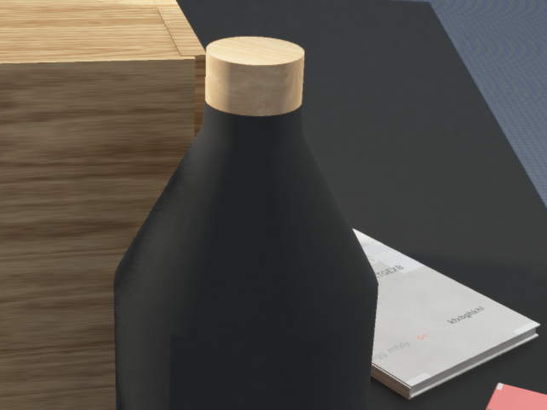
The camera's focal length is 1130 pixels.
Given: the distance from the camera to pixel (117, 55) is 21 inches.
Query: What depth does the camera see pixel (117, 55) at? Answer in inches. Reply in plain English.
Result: It's 21 inches away.
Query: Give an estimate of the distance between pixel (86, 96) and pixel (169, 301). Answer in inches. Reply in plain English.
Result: 5.8 inches
